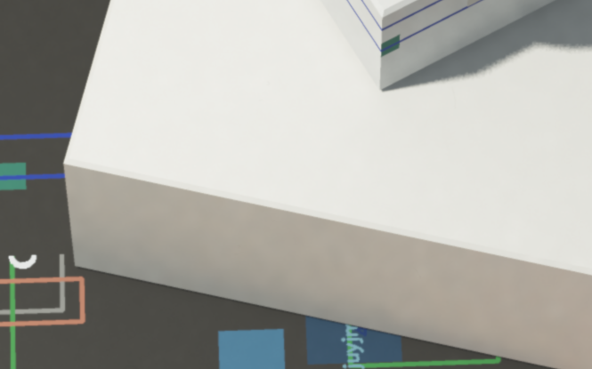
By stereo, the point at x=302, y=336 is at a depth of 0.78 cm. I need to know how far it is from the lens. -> I think there's been a mix-up: it looks like 0.779 metres, not 0.78 cm.
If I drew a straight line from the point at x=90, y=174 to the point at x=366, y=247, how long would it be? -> 0.05 metres.
